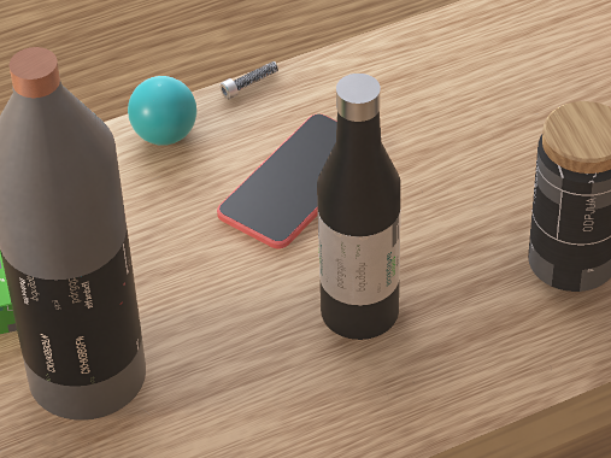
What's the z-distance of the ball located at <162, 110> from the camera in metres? Its depth is about 1.57 m.
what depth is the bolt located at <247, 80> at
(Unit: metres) The camera is 1.65 m from the bolt located at <247, 80>.
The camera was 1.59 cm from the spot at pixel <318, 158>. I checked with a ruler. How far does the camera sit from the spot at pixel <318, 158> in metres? That 1.59 cm doesn't fit this picture. I'd estimate 1.59 m.
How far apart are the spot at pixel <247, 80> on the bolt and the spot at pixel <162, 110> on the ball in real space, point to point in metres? About 0.11 m.
